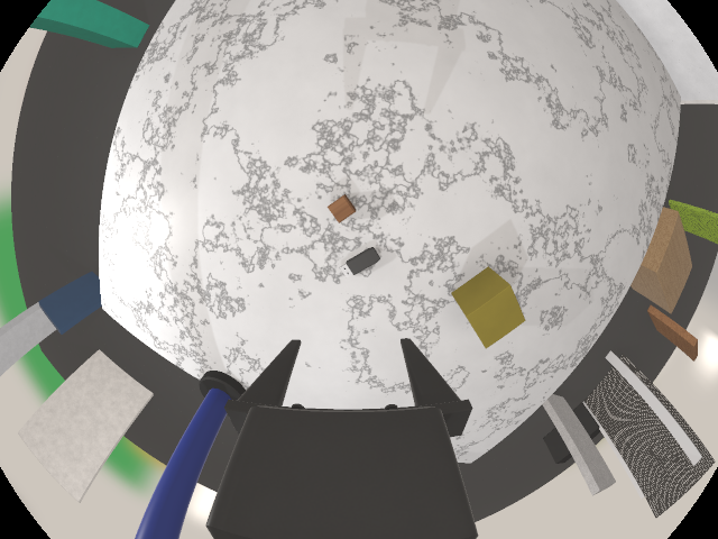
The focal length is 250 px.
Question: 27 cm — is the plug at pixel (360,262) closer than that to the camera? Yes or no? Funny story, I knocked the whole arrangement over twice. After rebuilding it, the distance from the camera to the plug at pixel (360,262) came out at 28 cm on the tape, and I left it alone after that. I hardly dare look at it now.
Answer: no

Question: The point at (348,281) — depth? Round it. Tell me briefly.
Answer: 30 cm from the camera.

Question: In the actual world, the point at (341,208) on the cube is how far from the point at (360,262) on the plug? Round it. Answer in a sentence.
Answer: It comes to 6 cm.

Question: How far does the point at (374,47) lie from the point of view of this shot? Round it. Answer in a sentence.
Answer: It's 20 cm away.

